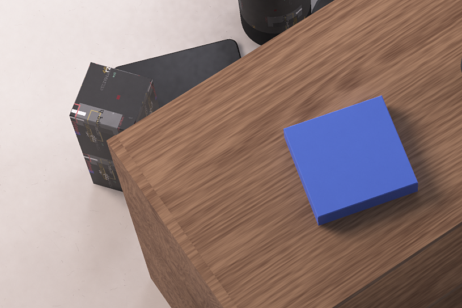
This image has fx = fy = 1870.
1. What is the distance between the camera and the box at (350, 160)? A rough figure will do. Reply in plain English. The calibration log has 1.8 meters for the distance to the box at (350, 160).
That's 1.8 meters.
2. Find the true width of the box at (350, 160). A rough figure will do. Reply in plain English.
0.1 meters wide.
